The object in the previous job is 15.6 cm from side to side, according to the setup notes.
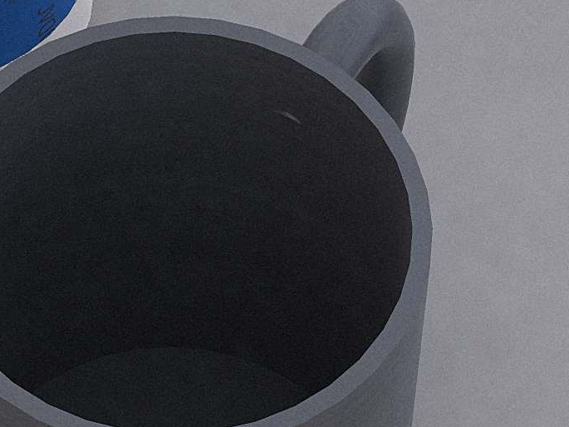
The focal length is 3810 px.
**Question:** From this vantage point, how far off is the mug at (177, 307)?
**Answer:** around 65.6 cm

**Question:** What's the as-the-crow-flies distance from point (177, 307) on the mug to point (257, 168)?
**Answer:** around 4.9 cm

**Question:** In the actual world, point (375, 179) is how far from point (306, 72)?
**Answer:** around 2 cm

